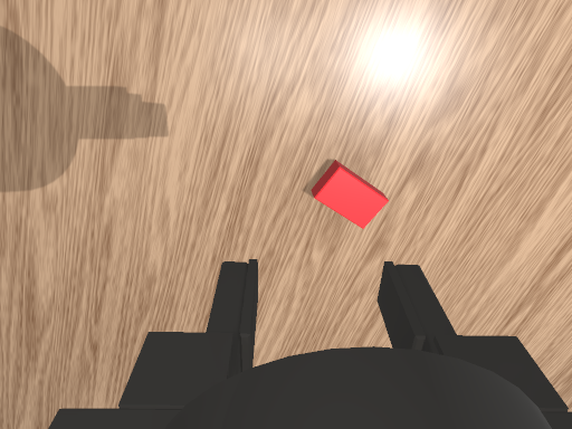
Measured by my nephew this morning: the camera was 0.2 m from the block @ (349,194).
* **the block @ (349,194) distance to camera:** 0.2 m
